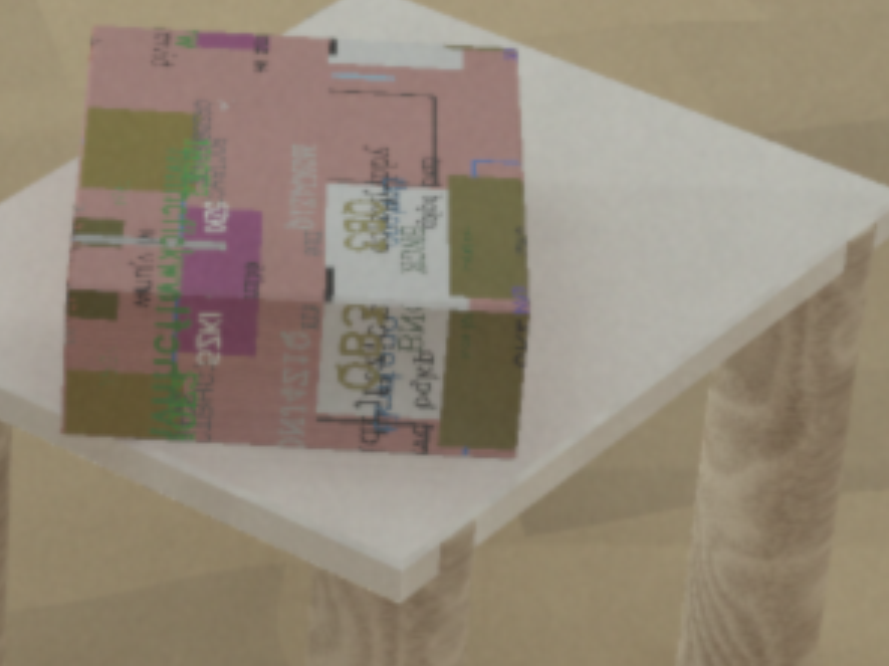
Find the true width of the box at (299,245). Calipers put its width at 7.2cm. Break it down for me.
Actual size ≈ 7.2 cm (from the question)
No estimate is needed, so the answer is 7.2 cm.
